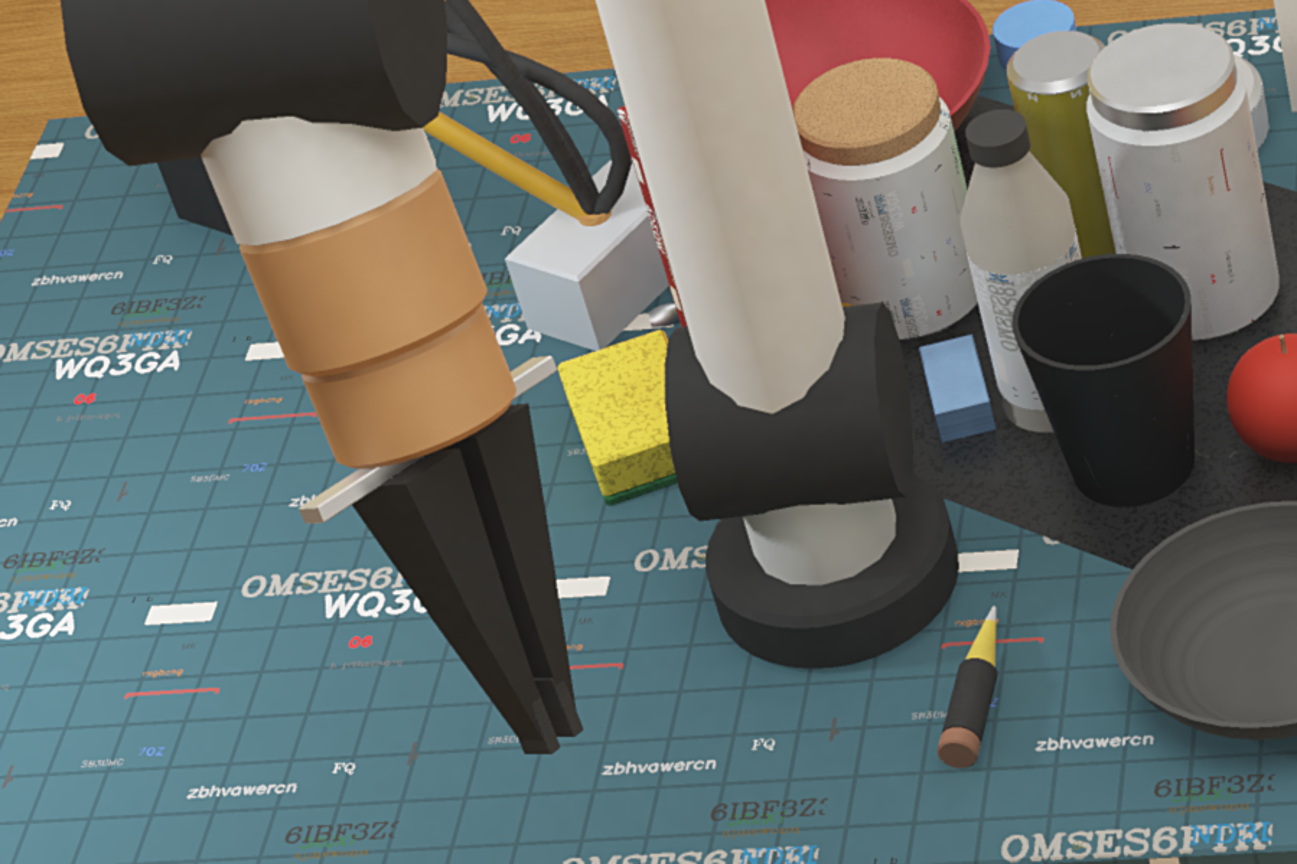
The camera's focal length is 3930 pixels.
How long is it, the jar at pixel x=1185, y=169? Approximately 0.16 m.
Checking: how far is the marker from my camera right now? Approximately 1.83 m.
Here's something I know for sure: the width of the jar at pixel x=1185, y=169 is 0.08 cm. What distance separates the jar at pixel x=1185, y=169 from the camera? Approximately 1.96 m.
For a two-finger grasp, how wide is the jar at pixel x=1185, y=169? That 0.08 cm doesn't fit this picture. I'd estimate 0.08 m.
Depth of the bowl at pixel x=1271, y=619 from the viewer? Approximately 1.86 m.
